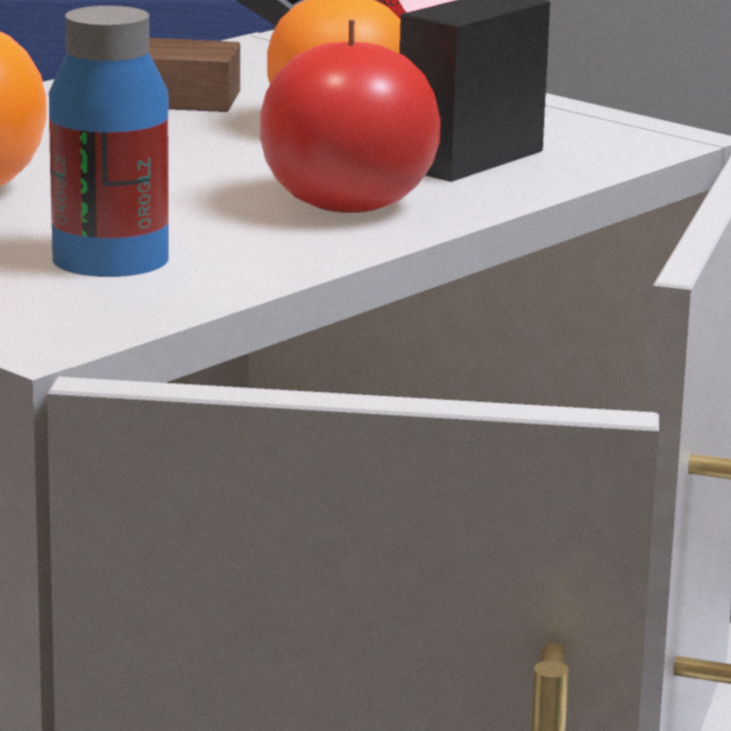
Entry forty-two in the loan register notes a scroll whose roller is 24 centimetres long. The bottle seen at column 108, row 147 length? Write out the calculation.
Distance ≈ 91.9 cm
Endpoints: (108, 6), (108, 276)
Span in the image = 276 − 6 = 270 px
Focal length ≈ 2540 px
Physical span = distance × span in the image / focal length = 91.9 × 270 / 2540 = 9.8 cm
